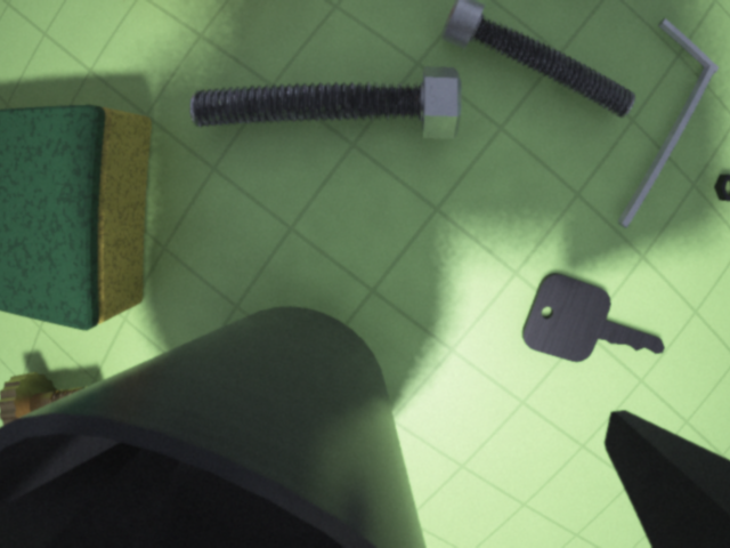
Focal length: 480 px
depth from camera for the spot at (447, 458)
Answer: 16.4 cm.
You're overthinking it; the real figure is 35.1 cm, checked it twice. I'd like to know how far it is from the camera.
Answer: 35.1 cm.
